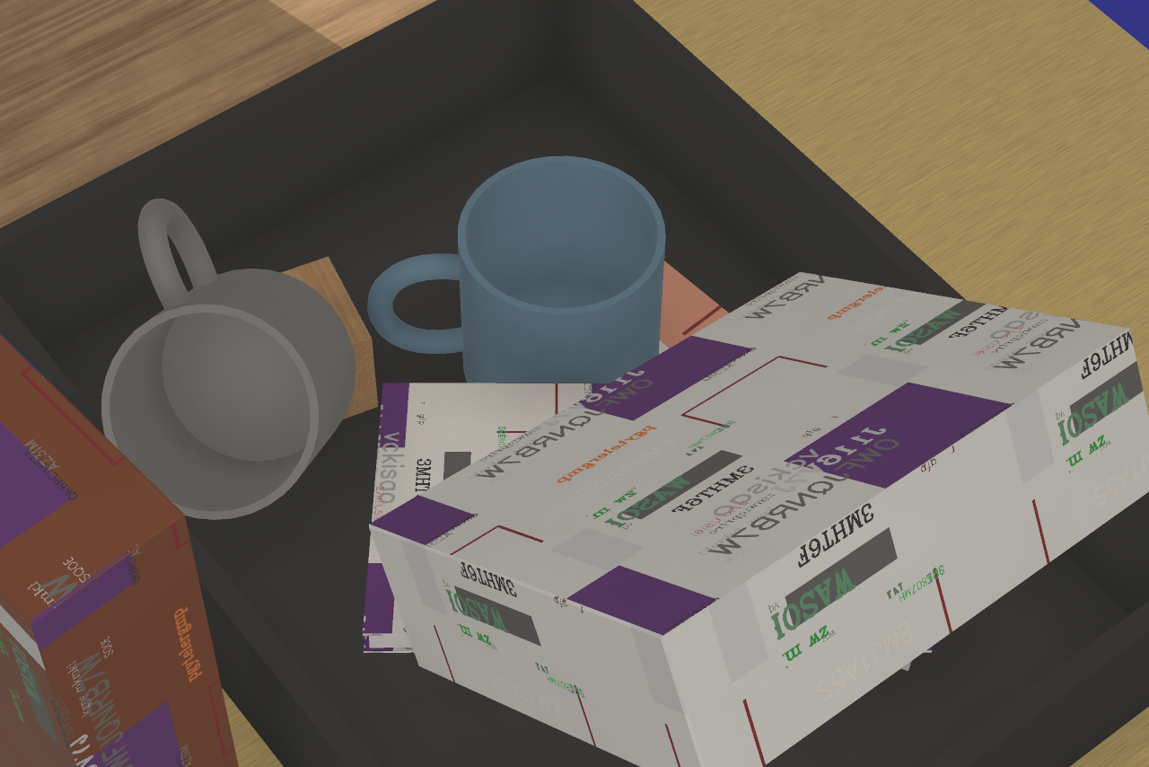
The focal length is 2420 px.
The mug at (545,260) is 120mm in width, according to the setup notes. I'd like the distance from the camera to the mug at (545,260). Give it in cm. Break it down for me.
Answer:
Actual size ≈ 12.0 cm (from the question)
Edges: (386, 269), (662, 269)
Apparent size = 662 − 386 = 276 px
Depth = focal length × actual size ÷ apparent size = 2420 × 12.0 ÷ 276 = 105.2 cm
